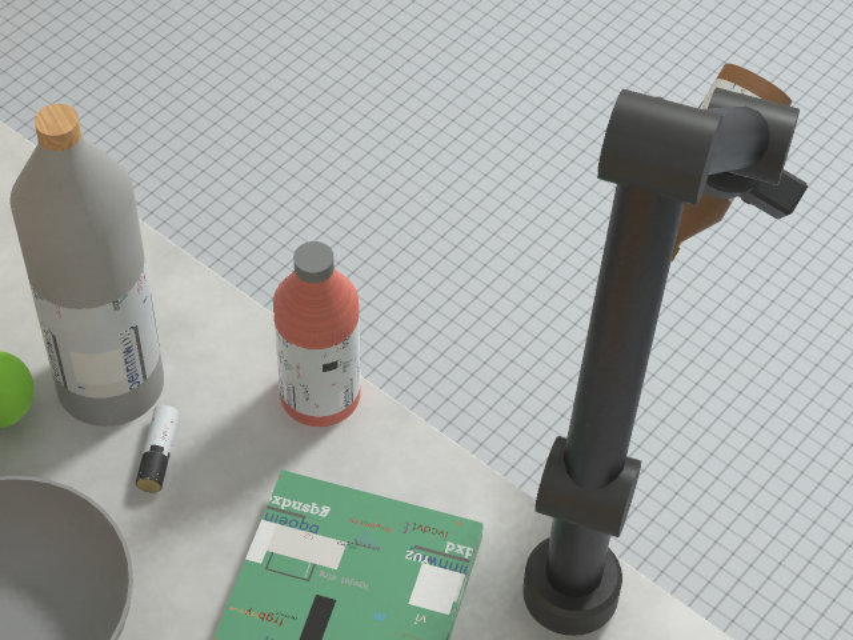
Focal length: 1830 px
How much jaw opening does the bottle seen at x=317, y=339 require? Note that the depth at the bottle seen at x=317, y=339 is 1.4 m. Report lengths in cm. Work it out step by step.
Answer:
Distance ~ 140.0 cm (your figure)
Opposite edges: (275, 334), (359, 334)
Span in the image = 359 - 275 = 84 px
Physical span = distance * span in the image / focal length = 140.0 * 84 / 1830 = 6.4 cm
